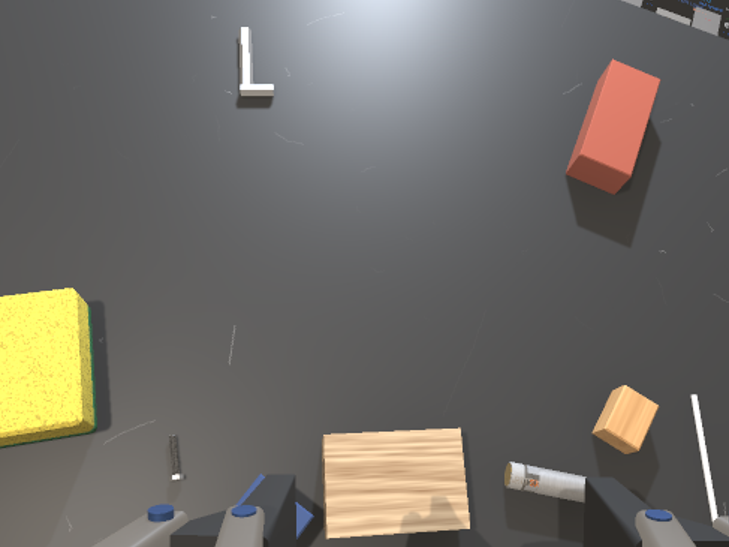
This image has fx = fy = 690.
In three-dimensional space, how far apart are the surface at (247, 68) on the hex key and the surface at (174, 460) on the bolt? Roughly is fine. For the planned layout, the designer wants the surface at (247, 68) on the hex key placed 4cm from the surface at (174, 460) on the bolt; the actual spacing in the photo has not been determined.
~26cm

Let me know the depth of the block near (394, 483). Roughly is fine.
~36cm

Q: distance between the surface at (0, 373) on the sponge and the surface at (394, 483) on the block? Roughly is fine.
~21cm

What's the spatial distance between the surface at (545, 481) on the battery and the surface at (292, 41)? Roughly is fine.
~33cm

